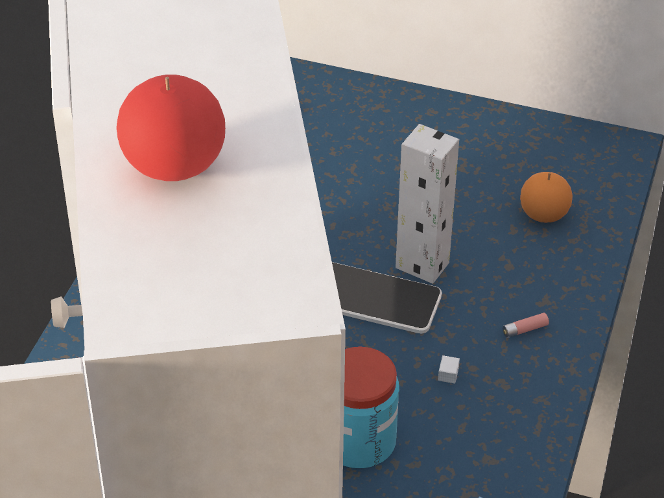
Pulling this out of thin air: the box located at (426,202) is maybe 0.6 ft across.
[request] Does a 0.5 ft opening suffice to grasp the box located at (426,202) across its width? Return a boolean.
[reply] true
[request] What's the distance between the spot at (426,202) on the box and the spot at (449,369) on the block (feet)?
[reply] 0.6
